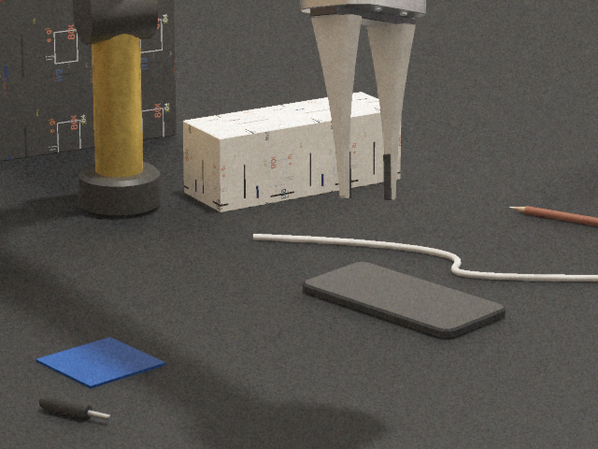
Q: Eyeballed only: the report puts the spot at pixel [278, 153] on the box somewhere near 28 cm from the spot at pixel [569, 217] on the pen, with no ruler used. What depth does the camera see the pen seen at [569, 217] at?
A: Approximately 199 cm.
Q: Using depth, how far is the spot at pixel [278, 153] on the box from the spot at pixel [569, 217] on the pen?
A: Approximately 27 cm.
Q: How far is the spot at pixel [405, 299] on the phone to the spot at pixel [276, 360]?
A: Approximately 15 cm.
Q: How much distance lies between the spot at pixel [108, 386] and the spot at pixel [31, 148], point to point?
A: Approximately 60 cm.
